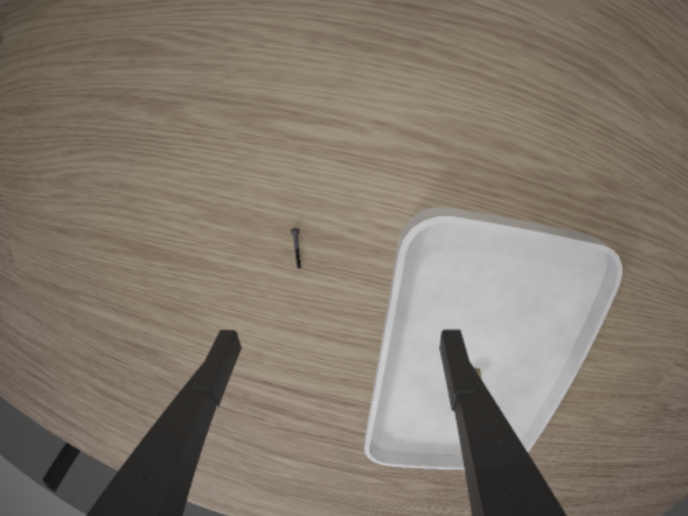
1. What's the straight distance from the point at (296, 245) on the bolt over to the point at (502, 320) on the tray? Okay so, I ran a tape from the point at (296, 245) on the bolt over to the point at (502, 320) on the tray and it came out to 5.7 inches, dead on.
5.7 inches
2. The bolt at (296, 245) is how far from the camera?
about 8.5 inches
